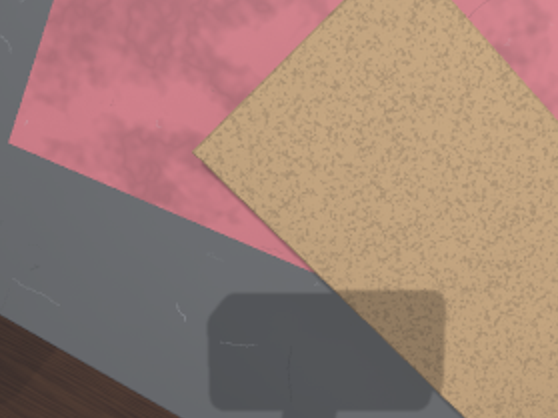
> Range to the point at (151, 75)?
Around 0.248 m.
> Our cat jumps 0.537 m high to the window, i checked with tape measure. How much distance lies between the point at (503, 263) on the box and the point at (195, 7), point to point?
Around 0.145 m.
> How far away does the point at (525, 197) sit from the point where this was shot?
Around 0.209 m.
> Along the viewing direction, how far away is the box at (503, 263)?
Around 0.216 m.
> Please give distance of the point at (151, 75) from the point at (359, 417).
Around 0.161 m.
